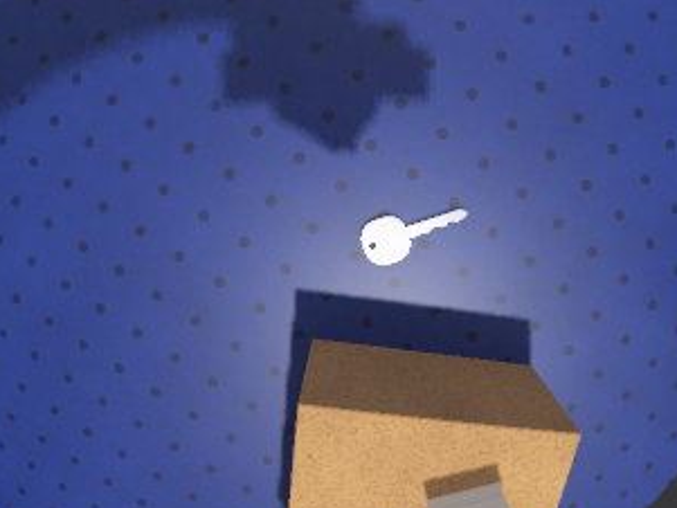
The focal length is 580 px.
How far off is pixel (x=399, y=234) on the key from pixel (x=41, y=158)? 21.2 cm
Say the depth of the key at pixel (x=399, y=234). 31 cm
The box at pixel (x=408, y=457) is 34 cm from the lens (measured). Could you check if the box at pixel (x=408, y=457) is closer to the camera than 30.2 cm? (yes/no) No
